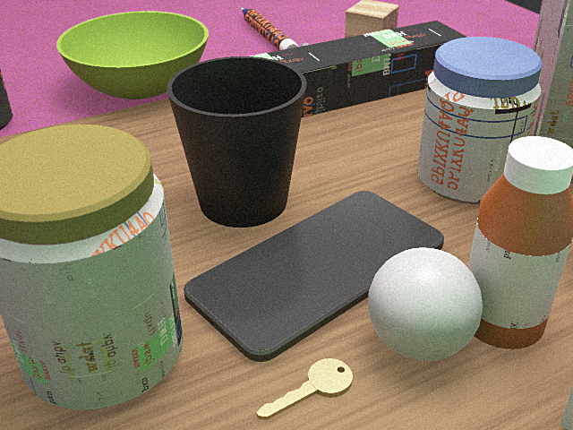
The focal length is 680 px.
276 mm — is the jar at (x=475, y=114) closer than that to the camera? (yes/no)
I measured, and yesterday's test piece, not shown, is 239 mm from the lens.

no

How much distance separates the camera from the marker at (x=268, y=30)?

692 mm

